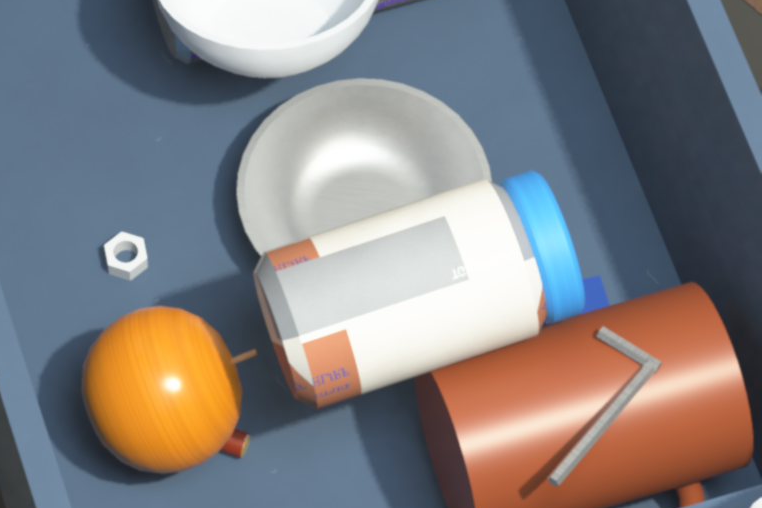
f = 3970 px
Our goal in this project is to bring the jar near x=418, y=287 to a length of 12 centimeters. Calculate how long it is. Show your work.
Depth: about 147.2 cm
Edges: (270, 336), (569, 237)
Span in pixels = sqrt((569 - 270)^2 + (336 - 237)^2) = 315 px
Real span = depth * span in pixels / focal length = 147.2 * 315 / 3970 = 11.7 cm
